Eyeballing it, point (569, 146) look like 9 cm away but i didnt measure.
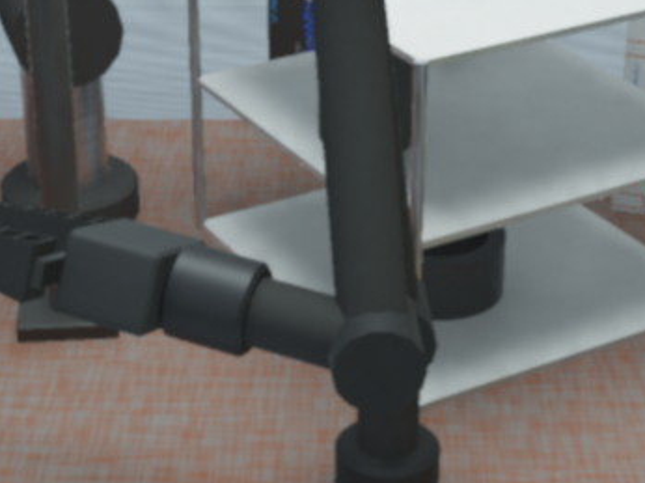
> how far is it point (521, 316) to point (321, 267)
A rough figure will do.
17 cm.
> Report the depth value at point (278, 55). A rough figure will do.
160 cm.
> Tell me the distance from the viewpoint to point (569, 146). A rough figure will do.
131 cm.
